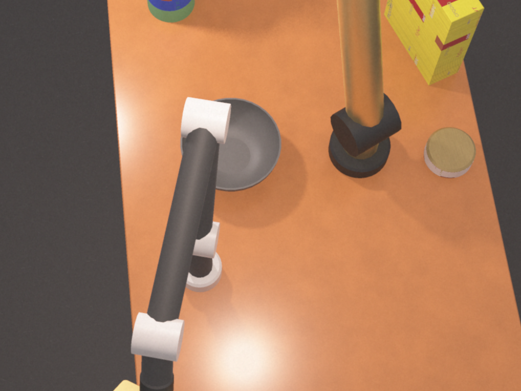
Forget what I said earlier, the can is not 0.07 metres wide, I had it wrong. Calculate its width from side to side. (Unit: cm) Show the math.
Depth: about 185.9 cm
Edges: (426, 143), (472, 161)
Apparent size = sqrt((472 - 426)^2 + (161 - 143)^2) = 49 px
Focal length: about 1090 px
True size = depth * apparent size / focal length = 185.9 * 49 / 1090 = 8.4 cm
